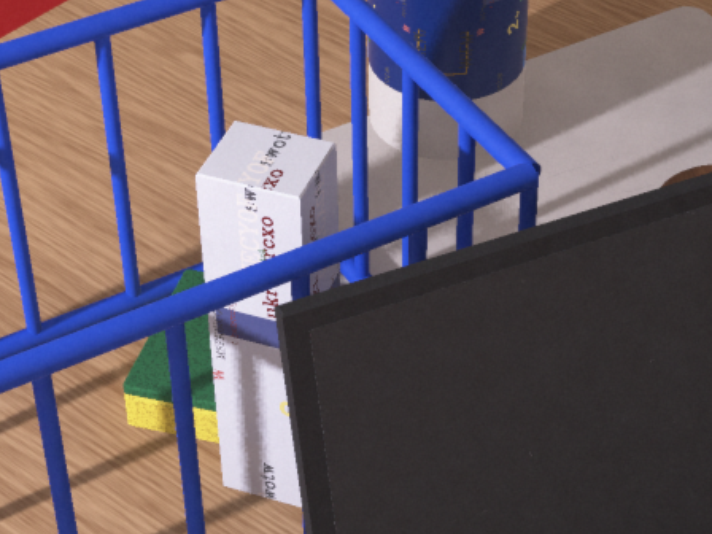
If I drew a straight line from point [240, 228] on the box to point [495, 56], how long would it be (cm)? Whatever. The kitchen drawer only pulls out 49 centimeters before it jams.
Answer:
29.4 centimeters
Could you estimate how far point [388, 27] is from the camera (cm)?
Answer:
80.9 centimeters
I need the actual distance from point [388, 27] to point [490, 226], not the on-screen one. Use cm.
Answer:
19.9 centimeters
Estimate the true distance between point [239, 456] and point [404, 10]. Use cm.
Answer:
27.1 centimeters
